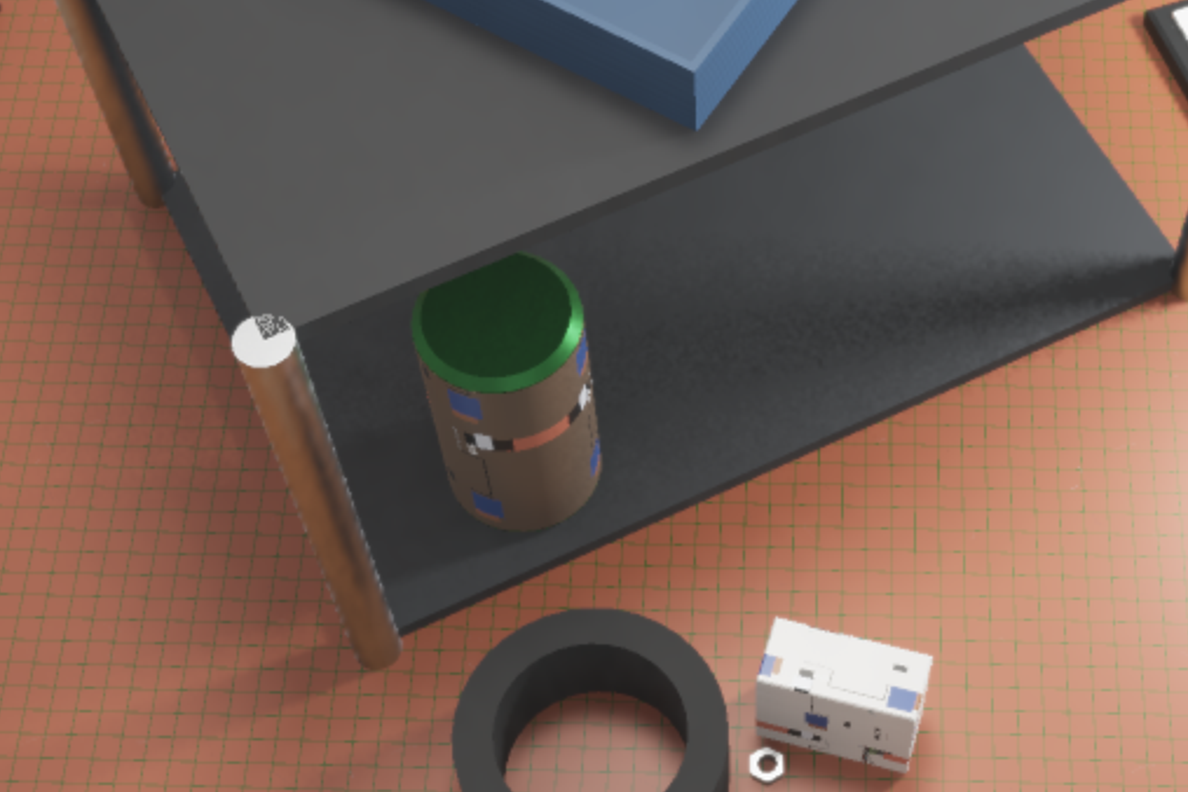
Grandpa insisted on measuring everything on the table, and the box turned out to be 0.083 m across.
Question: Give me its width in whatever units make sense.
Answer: 0.083 m

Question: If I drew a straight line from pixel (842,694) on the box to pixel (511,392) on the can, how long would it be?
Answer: around 0.225 m

